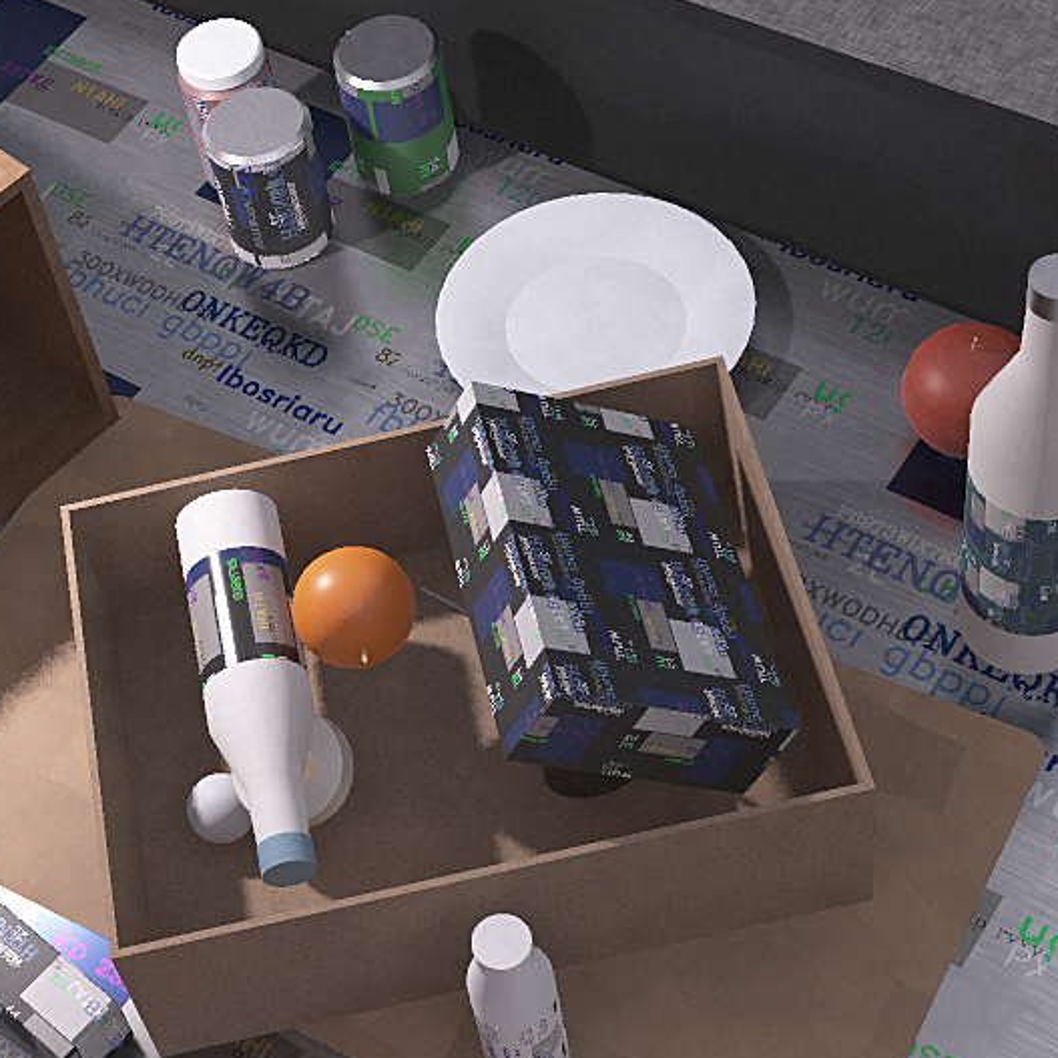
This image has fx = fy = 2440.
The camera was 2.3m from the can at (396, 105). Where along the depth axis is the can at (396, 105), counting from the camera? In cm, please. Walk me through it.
Distance from the camera = 230.0 cm (as stated)
No estimate is needed, so the answer is 230.0 cm.
